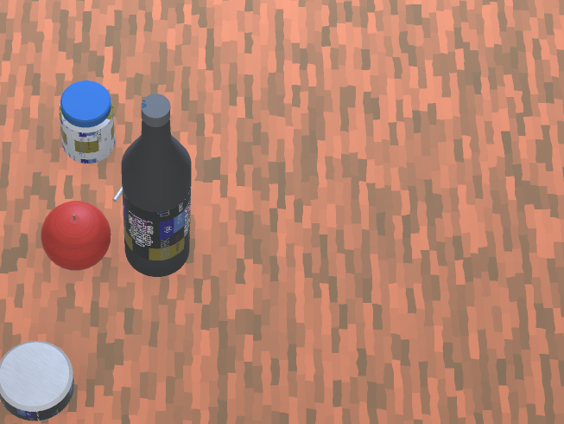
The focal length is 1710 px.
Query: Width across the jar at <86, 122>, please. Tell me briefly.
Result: Width-wise, the jar at <86, 122> comes in at 6 cm.
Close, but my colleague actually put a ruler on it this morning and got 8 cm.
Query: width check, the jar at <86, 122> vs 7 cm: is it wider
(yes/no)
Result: yes
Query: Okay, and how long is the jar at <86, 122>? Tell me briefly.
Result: The span of the jar at <86, 122> along its longest direction is 13 cm.
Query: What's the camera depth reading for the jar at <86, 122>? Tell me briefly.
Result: The range from the camera to the jar at <86, 122> is 258 cm.
